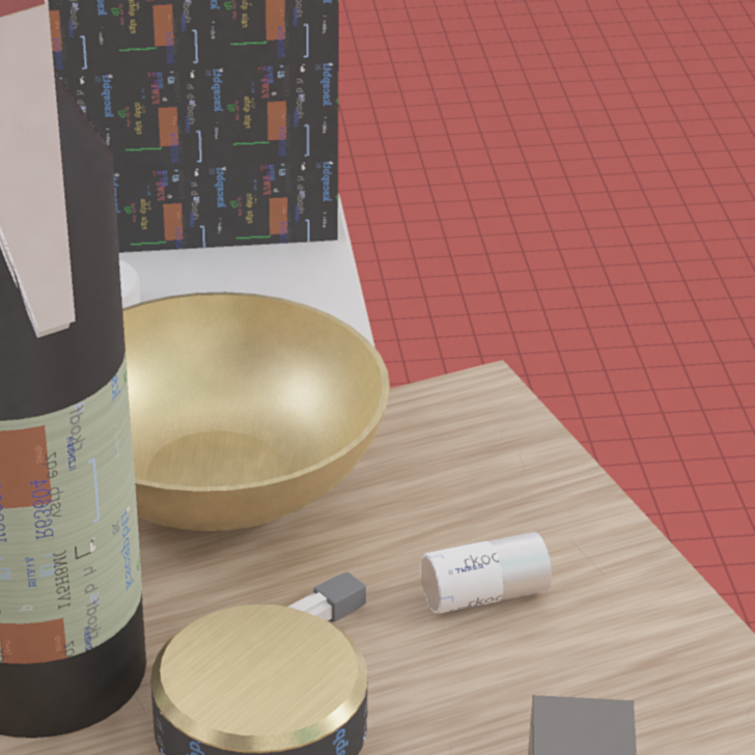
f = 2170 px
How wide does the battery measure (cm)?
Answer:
2.5
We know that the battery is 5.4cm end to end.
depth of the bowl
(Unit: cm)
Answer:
103.4
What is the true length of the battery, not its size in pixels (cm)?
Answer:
5.4
